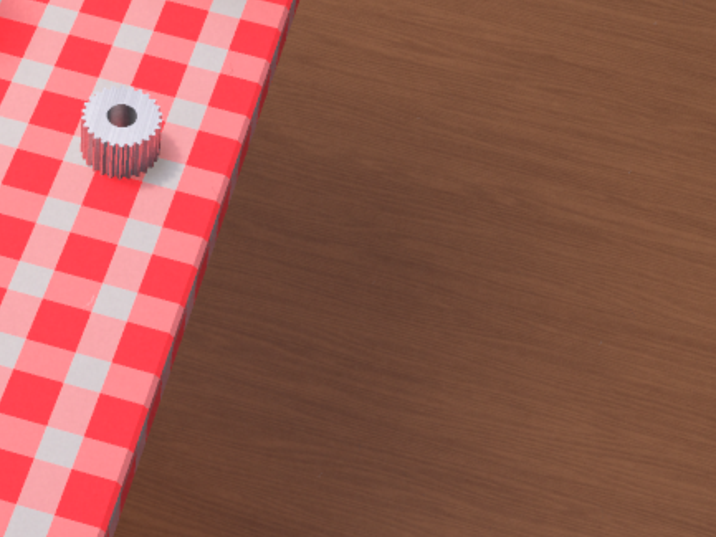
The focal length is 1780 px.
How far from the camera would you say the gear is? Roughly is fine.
about 69cm
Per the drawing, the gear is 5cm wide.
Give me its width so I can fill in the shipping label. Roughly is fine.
5cm
